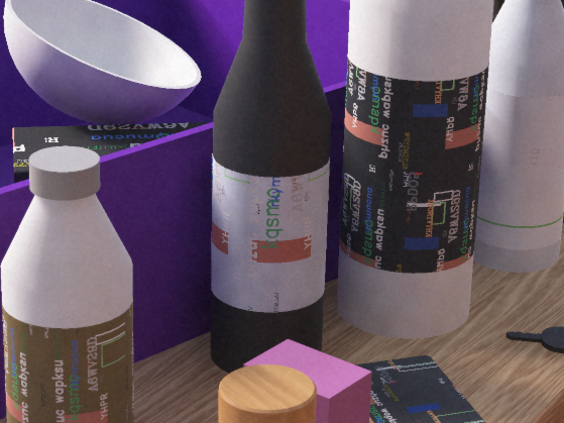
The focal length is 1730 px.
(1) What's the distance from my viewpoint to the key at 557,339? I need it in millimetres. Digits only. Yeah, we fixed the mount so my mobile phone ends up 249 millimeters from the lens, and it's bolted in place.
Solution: 949
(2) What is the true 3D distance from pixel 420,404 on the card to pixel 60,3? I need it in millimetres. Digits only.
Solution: 363
